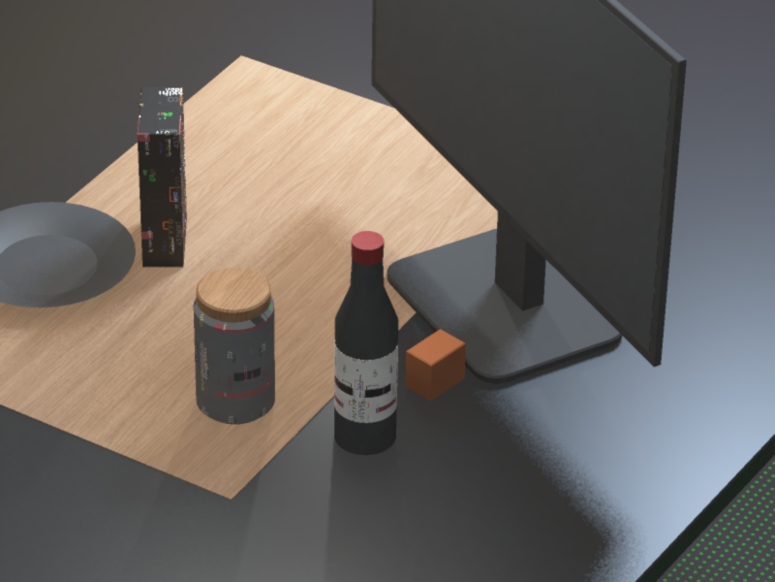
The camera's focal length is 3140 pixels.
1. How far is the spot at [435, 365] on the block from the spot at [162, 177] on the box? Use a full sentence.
Taking depth into account, the spot at [435, 365] on the block and the spot at [162, 177] on the box are 0.35 metres apart.
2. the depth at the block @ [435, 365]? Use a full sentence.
The distance between the lens and the block @ [435, 365] is 3.04 metres.
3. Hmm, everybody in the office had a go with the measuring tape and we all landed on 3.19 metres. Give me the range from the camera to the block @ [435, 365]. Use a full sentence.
Relative to the camera, the block @ [435, 365] sits at a depth of 3.19 metres.
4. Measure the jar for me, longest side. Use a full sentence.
The longest visible dimension of the jar is 0.16 metres.
